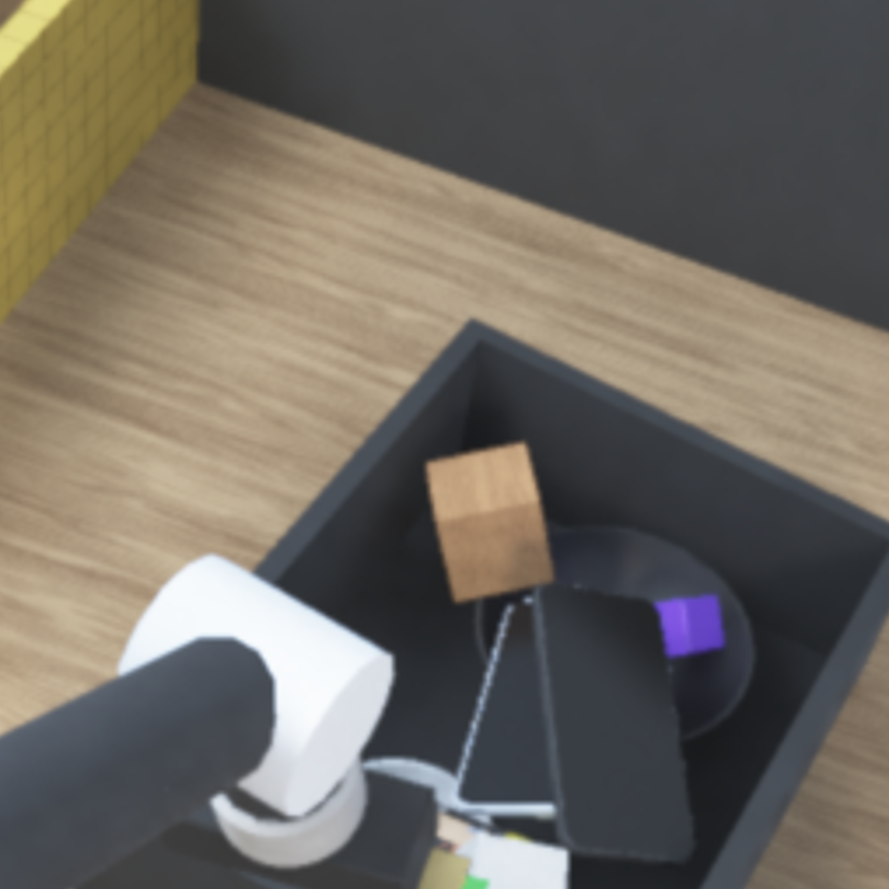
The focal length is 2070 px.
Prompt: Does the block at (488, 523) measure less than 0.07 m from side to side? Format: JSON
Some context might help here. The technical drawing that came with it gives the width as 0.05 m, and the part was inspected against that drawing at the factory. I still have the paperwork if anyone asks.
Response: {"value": true}

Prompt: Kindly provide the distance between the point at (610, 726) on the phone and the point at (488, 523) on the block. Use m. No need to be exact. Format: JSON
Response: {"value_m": 0.13}

